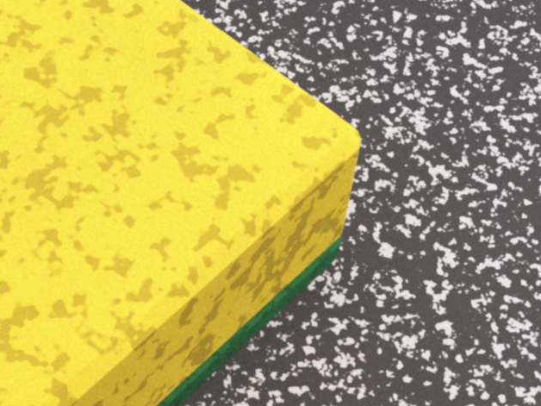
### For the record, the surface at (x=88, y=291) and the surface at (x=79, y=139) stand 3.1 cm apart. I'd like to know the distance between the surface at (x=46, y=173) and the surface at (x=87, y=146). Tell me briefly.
0.9 cm

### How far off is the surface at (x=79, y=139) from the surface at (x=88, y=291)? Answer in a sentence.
It comes to 3.1 cm.

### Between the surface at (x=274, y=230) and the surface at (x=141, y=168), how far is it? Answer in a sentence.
I get 2.5 cm.

